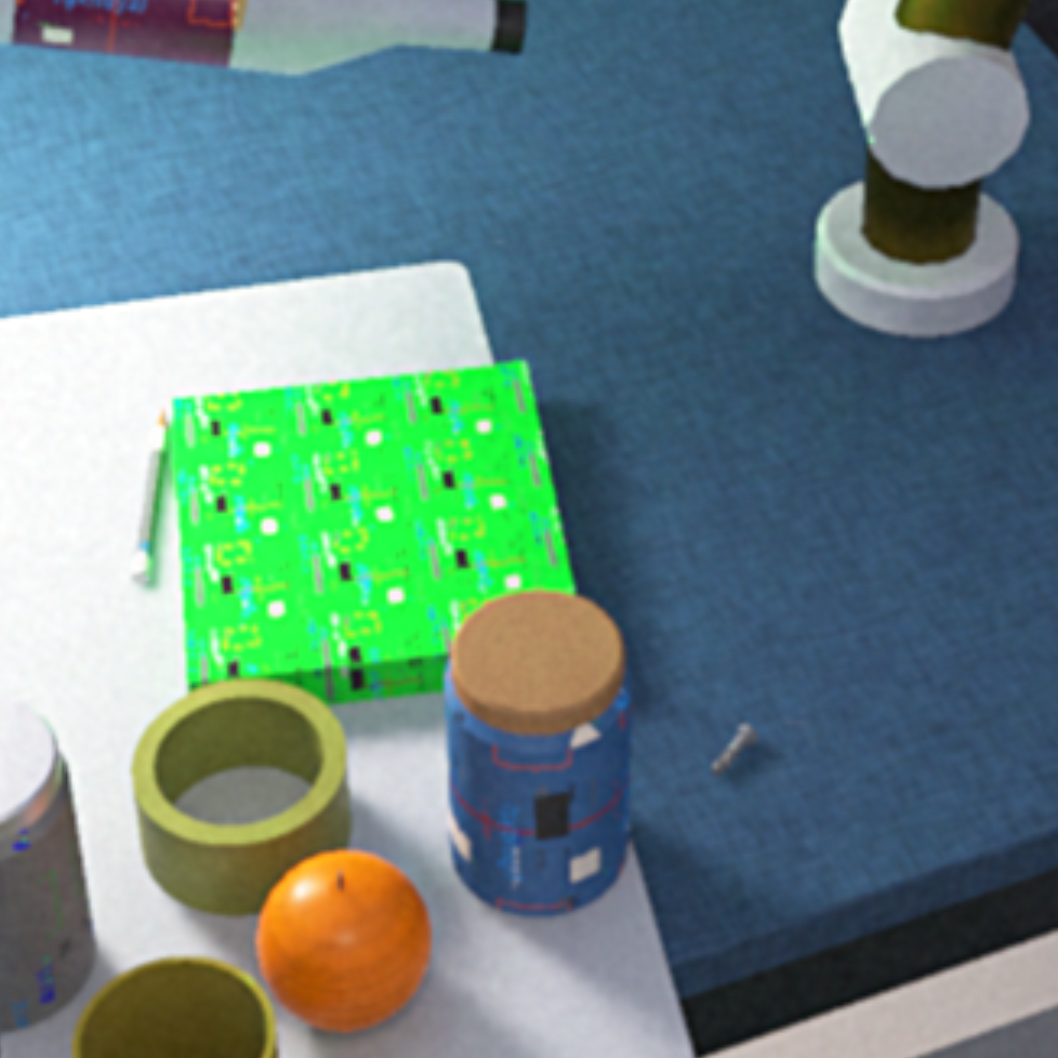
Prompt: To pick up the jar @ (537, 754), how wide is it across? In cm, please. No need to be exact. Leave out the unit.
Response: 8

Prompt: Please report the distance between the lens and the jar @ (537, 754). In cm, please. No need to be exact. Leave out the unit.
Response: 119

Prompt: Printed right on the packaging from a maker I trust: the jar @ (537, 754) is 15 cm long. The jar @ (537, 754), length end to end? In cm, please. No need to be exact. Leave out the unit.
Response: 15

